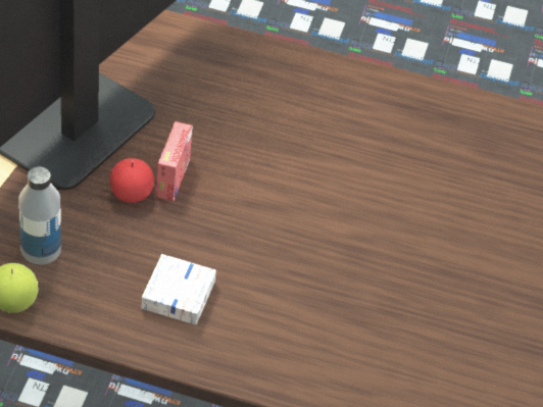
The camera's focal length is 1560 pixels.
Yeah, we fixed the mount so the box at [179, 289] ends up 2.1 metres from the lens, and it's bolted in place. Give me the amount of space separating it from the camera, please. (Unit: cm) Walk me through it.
Depth = 210.0 cm (given)
So the depth is 210.0 cm.
